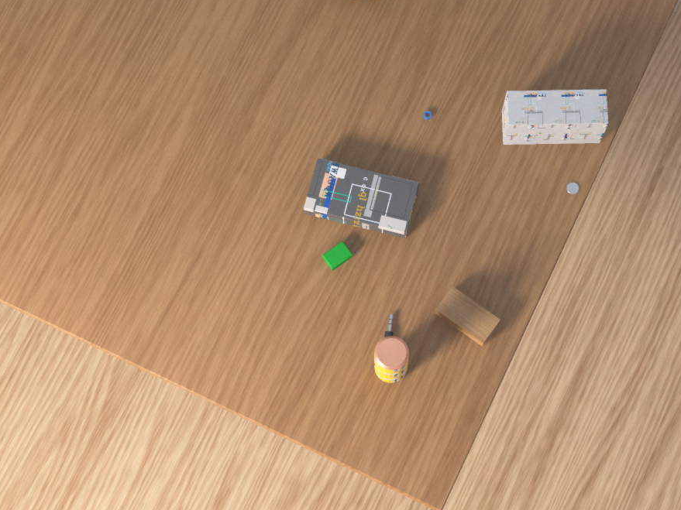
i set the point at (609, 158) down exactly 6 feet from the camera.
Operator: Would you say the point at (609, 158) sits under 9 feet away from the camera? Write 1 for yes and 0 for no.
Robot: 1
